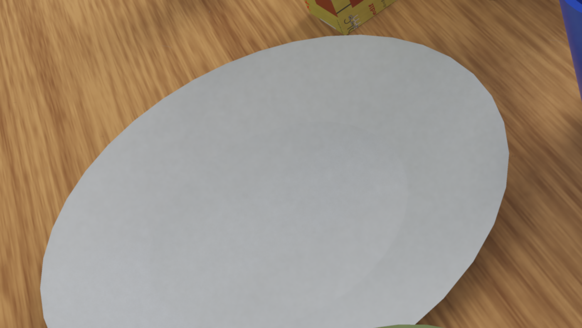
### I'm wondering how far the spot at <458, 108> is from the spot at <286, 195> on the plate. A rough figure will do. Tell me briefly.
roughly 8 centimetres

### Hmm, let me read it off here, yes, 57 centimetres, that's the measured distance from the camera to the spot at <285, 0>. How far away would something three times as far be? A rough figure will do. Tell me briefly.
That comes to 171 centimetres.

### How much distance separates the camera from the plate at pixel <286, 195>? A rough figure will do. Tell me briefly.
It's 45 centimetres away.

